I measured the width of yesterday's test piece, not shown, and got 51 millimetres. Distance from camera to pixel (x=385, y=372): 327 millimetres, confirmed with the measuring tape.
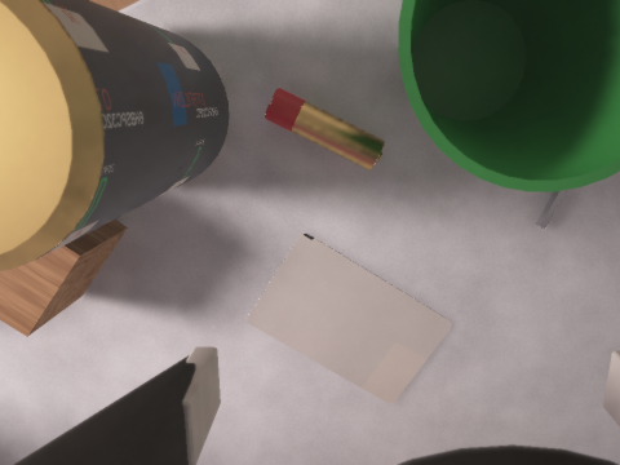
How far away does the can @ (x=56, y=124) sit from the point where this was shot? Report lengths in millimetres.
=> 134
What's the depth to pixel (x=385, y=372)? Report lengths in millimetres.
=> 327
